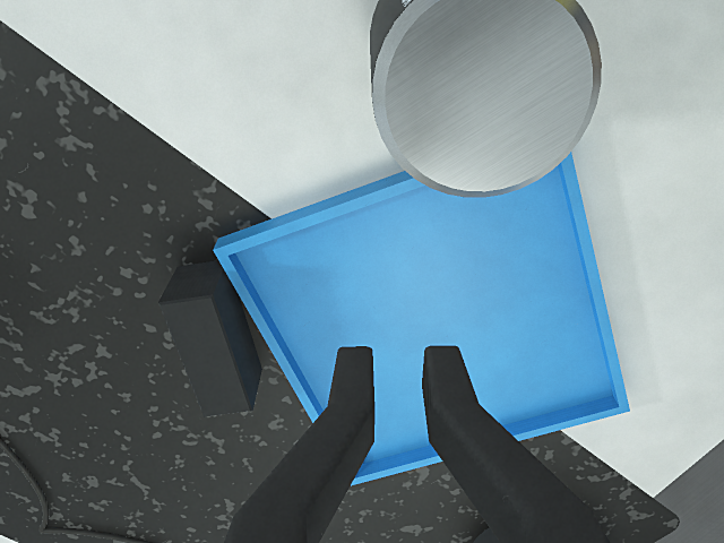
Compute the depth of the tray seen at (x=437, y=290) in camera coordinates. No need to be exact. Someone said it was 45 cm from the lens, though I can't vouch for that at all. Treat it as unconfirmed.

Roughly 36 cm

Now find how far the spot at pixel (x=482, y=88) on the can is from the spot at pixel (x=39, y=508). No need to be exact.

Roughly 45 cm

